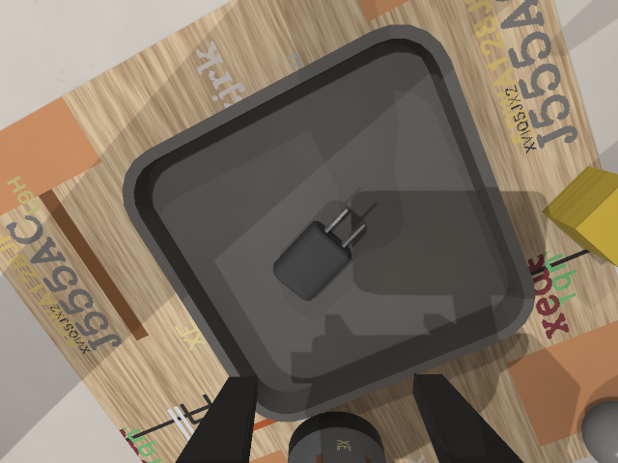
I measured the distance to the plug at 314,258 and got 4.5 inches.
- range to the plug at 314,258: 4.5 inches
